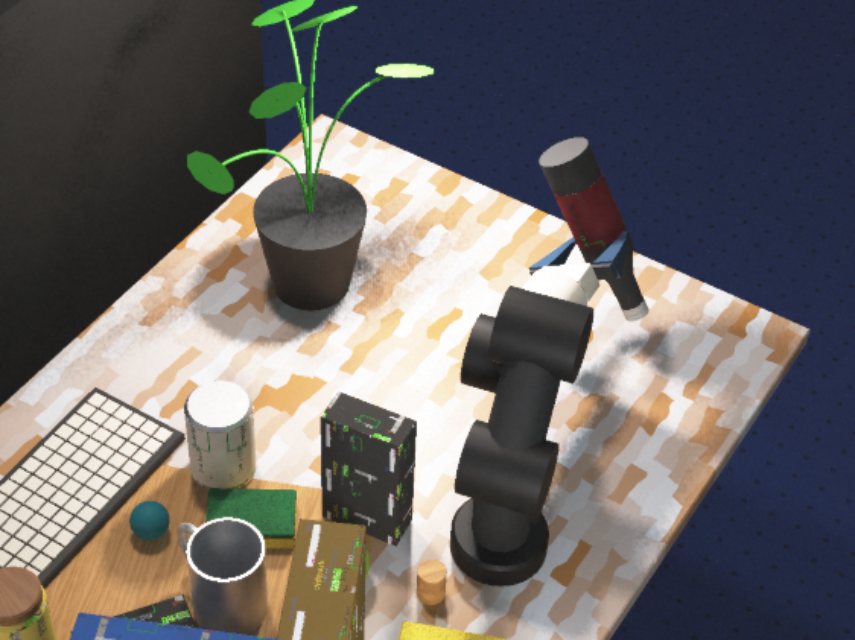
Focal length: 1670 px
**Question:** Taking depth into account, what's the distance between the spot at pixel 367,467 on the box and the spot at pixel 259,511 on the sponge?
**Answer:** 15 centimeters

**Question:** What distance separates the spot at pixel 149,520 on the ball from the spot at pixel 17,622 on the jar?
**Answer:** 24 centimeters

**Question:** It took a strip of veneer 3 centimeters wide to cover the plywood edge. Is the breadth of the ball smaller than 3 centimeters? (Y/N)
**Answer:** N

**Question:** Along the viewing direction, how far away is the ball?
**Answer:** 177 centimeters

